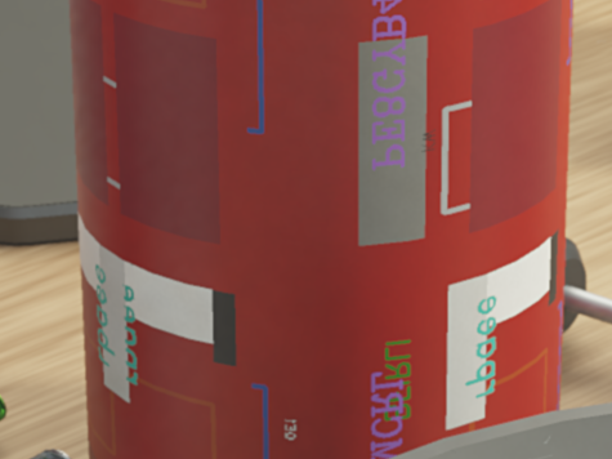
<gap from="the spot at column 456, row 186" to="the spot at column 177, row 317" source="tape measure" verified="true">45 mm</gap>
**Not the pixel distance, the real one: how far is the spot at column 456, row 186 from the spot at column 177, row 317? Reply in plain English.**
45 mm

